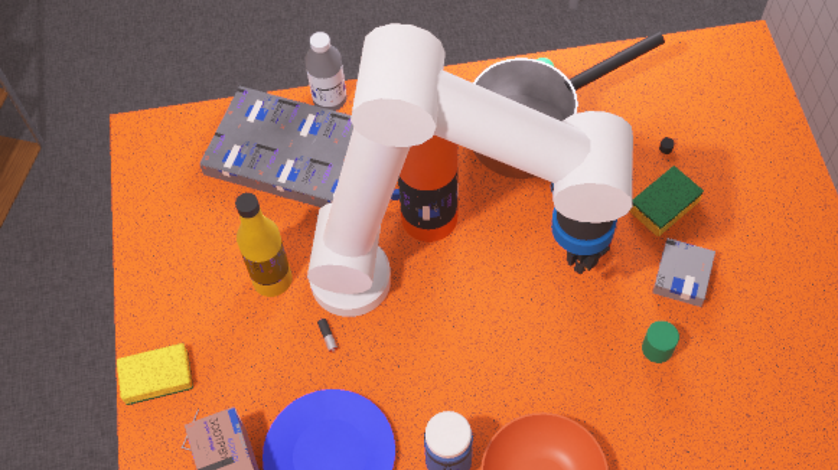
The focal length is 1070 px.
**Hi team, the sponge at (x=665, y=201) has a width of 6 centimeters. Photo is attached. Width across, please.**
6 centimeters.

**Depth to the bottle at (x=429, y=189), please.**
135 centimeters.

